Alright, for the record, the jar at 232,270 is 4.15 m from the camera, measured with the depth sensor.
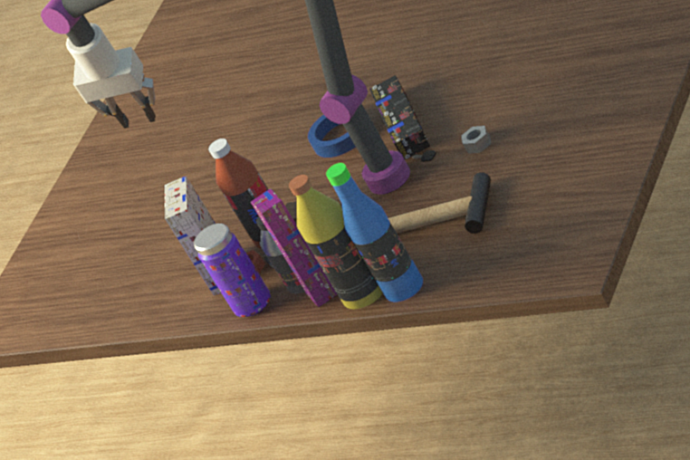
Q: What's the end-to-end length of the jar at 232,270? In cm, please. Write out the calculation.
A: Depth ≈ 415.0 cm (given)
Edge pixels: (205, 228), (258, 311)
Span in pixels = √((258 − 205)² + (311 − 228)²) = 98 px
Focal length ≈ 2790 px
True span = depth × span in pixels / focal length = 415.0 × 98 / 2790 = 14.6 cm
